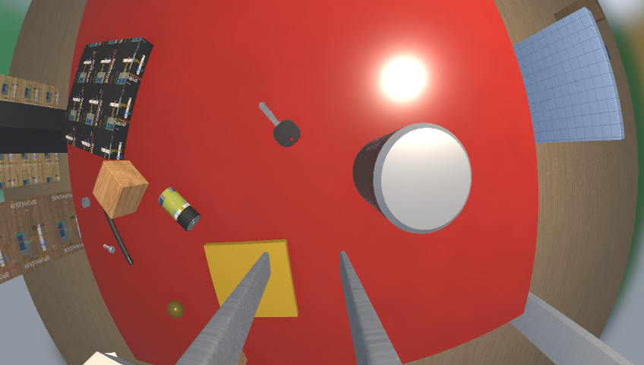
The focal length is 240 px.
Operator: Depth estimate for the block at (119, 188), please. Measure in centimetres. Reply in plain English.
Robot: Along the camera's viewing axis, the block at (119, 188) is 20.1 centimeters out.
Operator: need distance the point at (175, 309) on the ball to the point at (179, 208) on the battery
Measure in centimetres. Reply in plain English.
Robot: A string stretched from the point at (175, 309) on the ball to the point at (179, 208) on the battery would measure 14.8 centimeters.
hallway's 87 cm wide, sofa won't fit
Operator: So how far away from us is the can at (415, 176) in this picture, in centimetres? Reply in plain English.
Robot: In camera coordinates, the can at (415, 176) has a depth of 14 centimeters.
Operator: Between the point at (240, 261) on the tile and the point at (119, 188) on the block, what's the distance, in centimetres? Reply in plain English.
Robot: Taking depth into account, the point at (240, 261) on the tile and the point at (119, 188) on the block are 16.8 centimeters apart.
